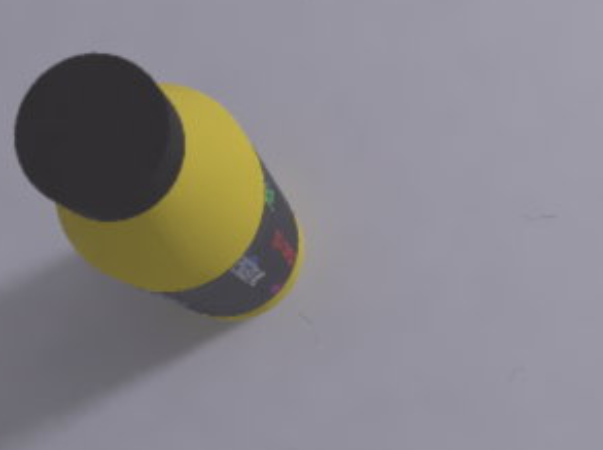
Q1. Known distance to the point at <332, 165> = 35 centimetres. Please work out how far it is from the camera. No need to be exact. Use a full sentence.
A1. Seen from the camera, the point at <332, 165> lies at a depth of 35 centimetres.

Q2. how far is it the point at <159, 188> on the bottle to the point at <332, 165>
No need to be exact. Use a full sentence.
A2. Taking depth into account, the point at <159, 188> on the bottle and the point at <332, 165> are 16 centimetres apart.

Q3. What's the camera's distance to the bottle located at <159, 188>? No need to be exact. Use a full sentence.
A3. The camera sees the bottle located at <159, 188> at a depth of 20 centimetres.

